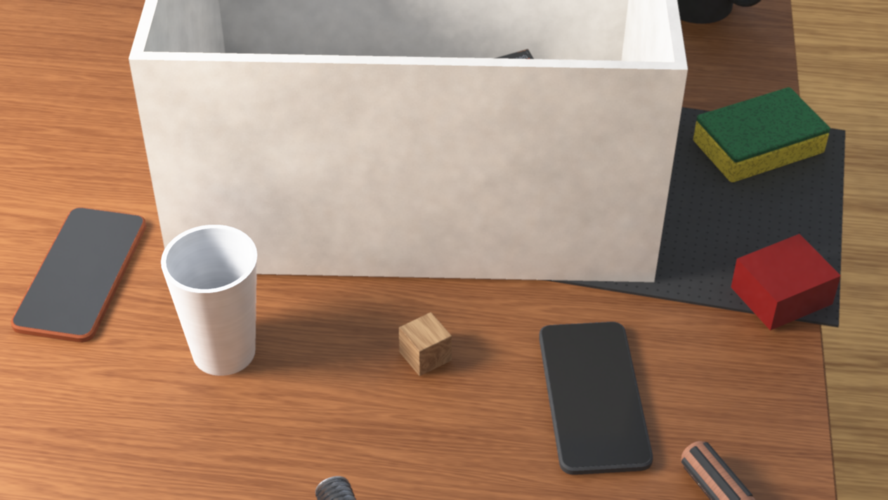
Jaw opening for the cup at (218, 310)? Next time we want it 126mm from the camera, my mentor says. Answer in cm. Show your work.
Distance ≈ 105.8 cm
Edge pixels: (173, 300), (255, 300)
Span in pixels = 255 − 173 = 82 px
Focal length ≈ 1440 px
Physical span = distance × span in pixels / focal length = 105.8 × 82 / 1440 = 6.0 cm
